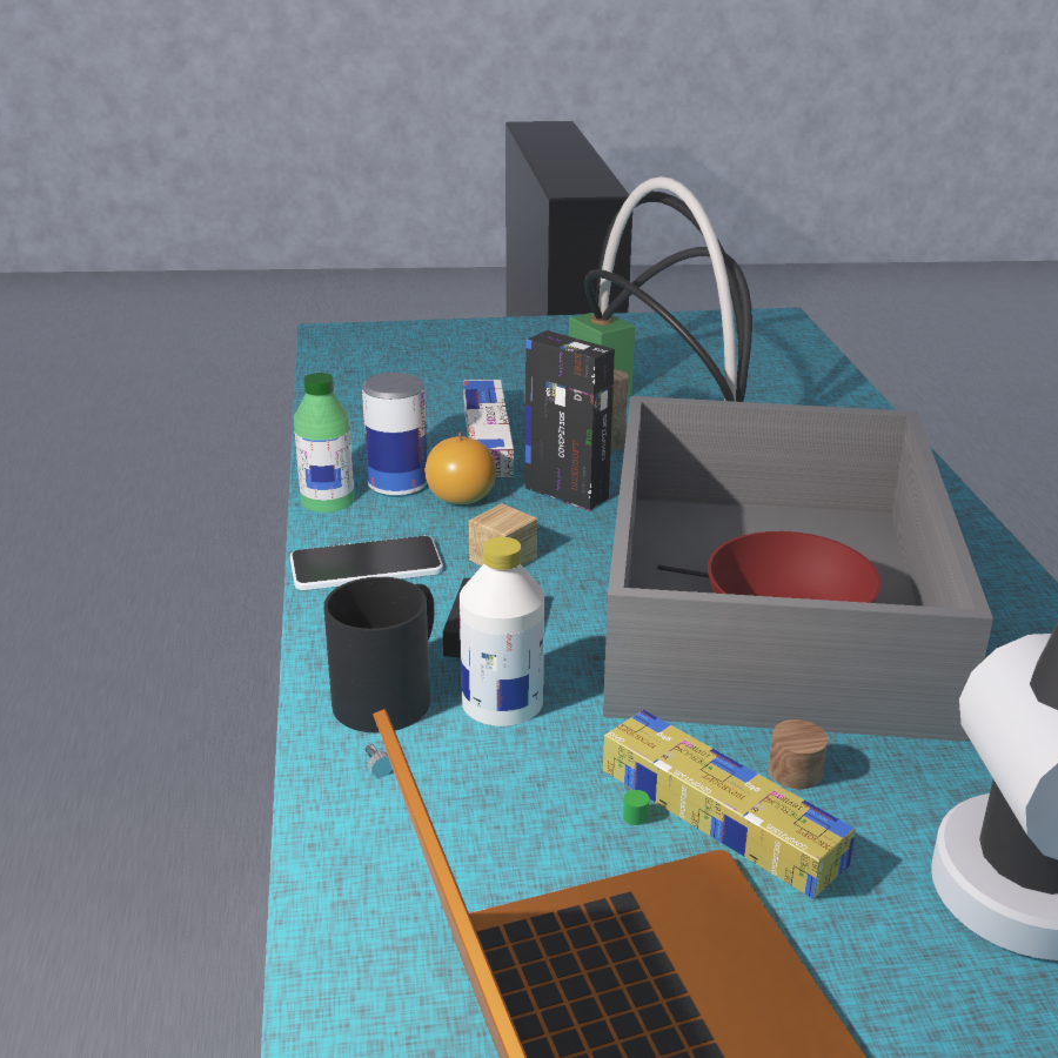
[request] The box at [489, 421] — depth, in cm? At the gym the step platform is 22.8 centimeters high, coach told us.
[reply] 151.4 centimeters.
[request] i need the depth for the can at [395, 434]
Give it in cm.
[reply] 138.3 centimeters.
